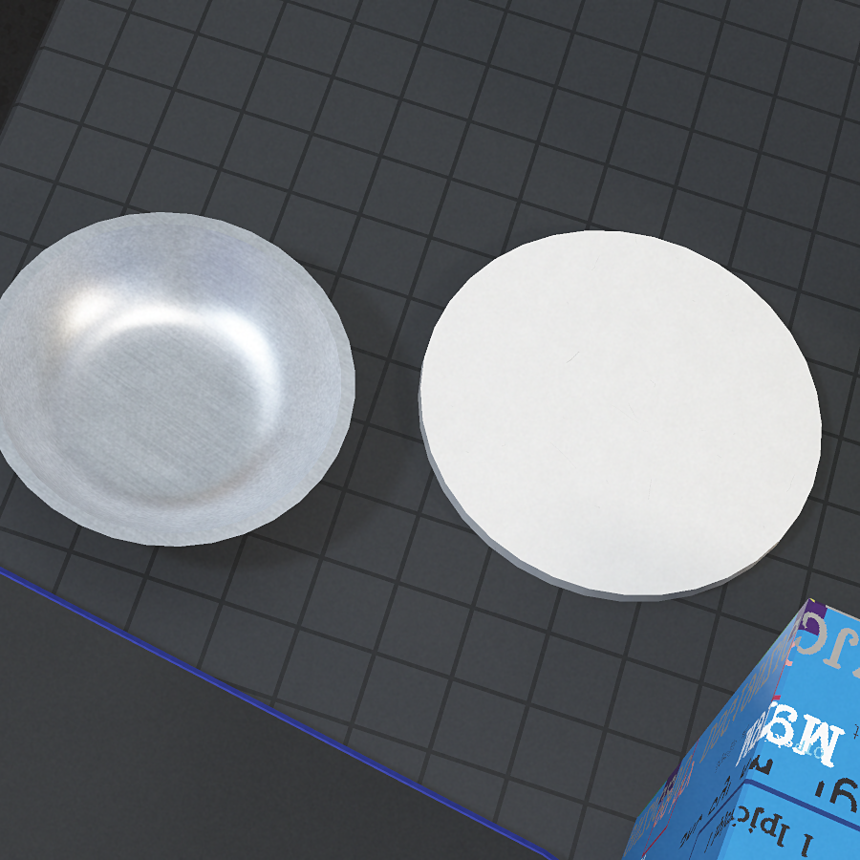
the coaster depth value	544 mm
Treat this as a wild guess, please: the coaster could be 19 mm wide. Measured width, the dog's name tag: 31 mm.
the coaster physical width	92 mm
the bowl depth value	537 mm
